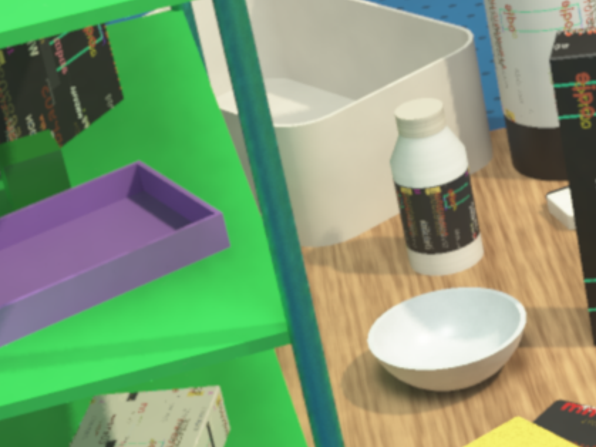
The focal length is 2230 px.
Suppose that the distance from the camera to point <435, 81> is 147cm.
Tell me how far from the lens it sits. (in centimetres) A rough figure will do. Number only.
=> 147
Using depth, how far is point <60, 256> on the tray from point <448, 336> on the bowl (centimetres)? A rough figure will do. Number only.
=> 29
